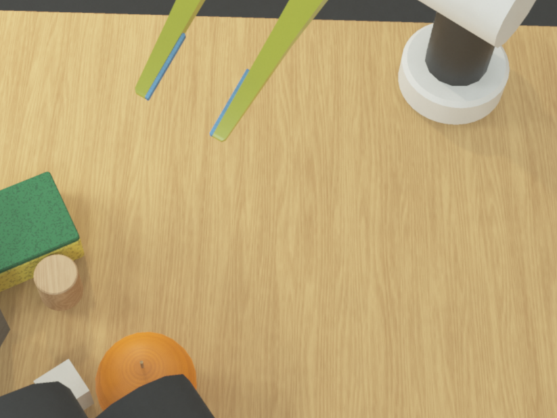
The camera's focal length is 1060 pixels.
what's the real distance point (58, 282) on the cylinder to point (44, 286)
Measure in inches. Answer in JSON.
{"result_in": 0.5}
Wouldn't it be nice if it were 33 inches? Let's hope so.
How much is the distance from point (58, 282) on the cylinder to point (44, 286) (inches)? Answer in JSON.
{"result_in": 0.5}
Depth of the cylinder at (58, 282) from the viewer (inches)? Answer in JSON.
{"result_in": 33.4}
